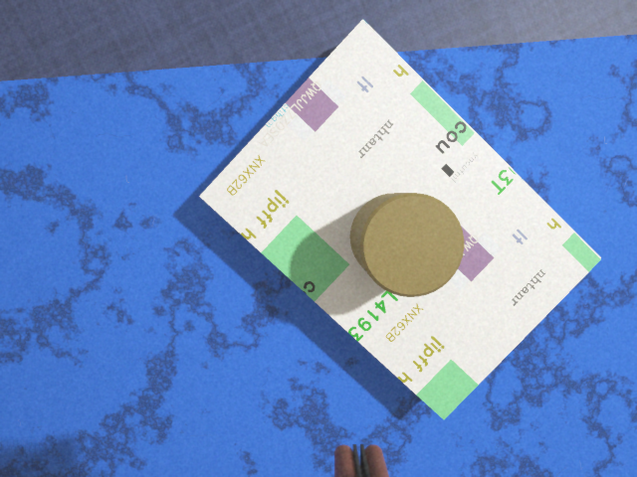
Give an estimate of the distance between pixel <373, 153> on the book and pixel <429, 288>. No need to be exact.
8 cm
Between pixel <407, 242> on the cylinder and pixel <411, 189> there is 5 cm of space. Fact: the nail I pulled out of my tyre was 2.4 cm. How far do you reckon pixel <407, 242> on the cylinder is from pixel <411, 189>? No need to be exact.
5 cm
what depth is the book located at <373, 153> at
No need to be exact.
24 cm
